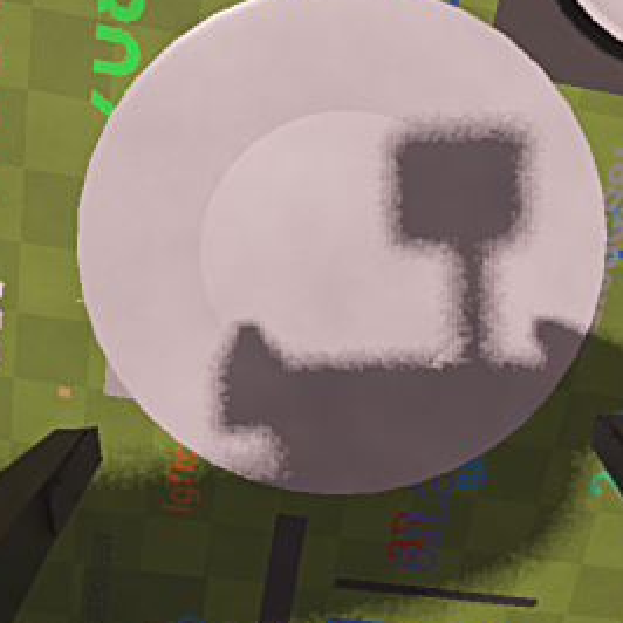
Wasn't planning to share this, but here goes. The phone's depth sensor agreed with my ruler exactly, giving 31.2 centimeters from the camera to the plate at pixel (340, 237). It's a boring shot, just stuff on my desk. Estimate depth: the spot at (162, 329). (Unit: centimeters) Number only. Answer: 32
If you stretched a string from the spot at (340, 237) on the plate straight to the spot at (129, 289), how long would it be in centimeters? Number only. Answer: 9.8
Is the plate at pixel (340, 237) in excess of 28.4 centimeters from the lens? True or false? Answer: True
